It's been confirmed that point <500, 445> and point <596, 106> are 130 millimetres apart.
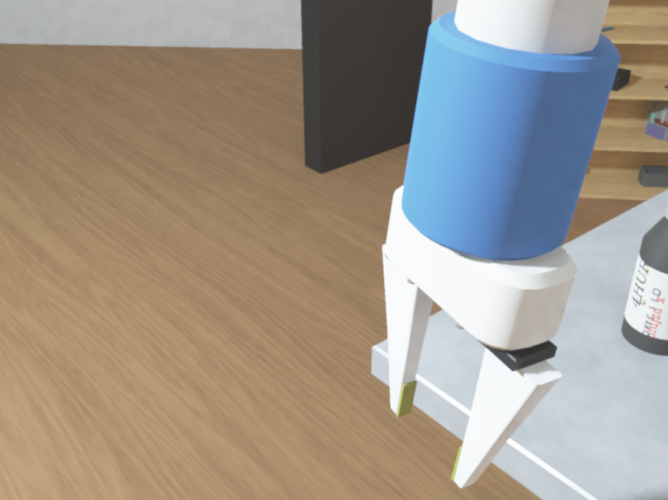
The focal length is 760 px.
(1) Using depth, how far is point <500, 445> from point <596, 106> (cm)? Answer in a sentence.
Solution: The segment joining point <500, 445> and point <596, 106> has a length of 13 centimetres.
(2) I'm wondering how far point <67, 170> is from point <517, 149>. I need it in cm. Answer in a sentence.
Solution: The direct distance between point <517, 149> and point <67, 170> works out to 203.9 centimetres.
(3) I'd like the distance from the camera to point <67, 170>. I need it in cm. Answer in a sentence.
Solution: The distance between the lens and point <67, 170> is 208.7 centimetres.
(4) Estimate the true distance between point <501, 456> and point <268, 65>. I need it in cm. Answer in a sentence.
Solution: A string stretched from point <501, 456> to point <268, 65> would measure 264.2 centimetres.
